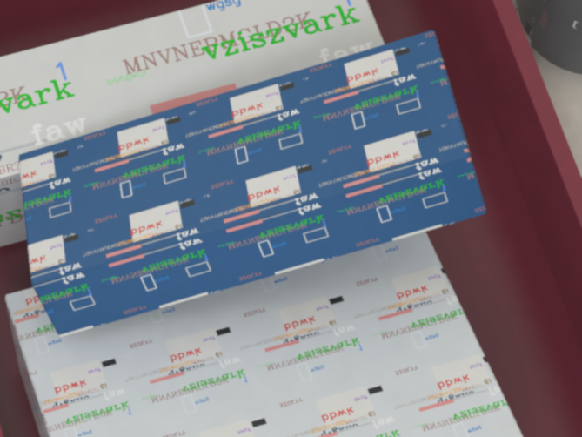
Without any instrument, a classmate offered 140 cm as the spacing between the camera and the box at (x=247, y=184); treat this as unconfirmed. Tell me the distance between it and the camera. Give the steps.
Physical span ≈ 20.1 cm
Edge pixels: (28, 247), (461, 121)
Span in pixels = √((461 − 28)² + (247 − 121)²) = 451 px
Focal length ≈ 2470 px
Distance from the camera = focal length × physical span / span in pixels = 2470 × 20.1 / 451 = 110.1 cm
